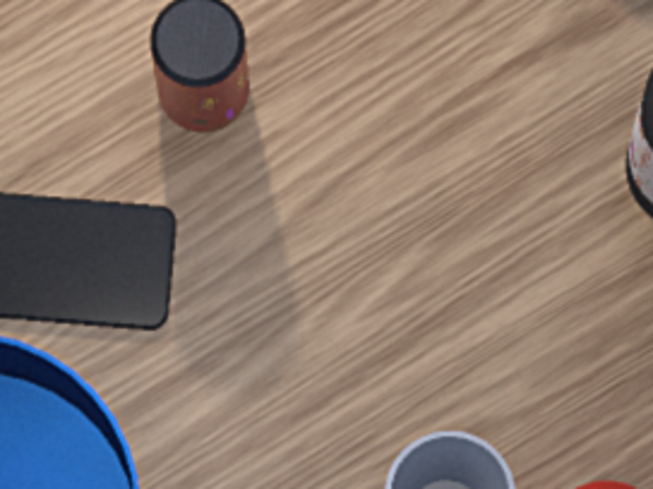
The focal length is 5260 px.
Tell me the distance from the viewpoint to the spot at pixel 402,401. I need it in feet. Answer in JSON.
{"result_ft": 9.9}
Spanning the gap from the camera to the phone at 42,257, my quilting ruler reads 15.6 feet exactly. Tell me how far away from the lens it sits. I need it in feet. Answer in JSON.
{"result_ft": 15.6}
